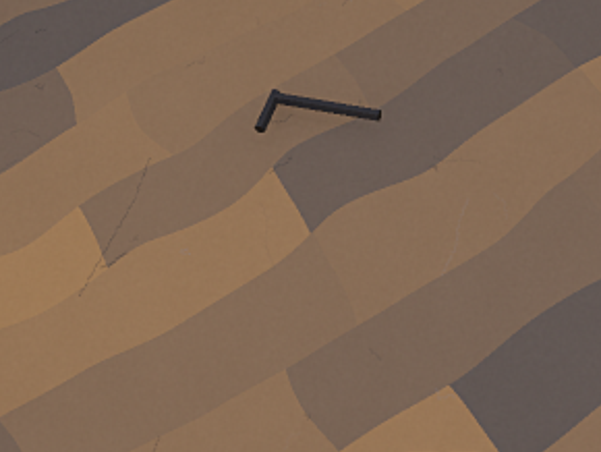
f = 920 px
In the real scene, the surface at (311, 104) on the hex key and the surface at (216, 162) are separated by 33 millimeters, point to point.
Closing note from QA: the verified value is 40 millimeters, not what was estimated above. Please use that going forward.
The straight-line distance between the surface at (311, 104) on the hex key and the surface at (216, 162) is 40 millimeters.
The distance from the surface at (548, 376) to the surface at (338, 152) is 109 millimeters.
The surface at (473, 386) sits 274 millimeters from the camera.
